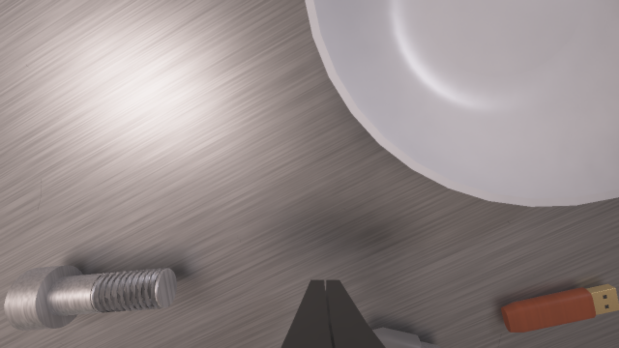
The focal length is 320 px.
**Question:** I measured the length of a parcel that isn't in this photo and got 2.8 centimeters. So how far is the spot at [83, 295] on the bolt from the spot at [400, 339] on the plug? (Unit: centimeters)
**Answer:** ~15.9 centimeters

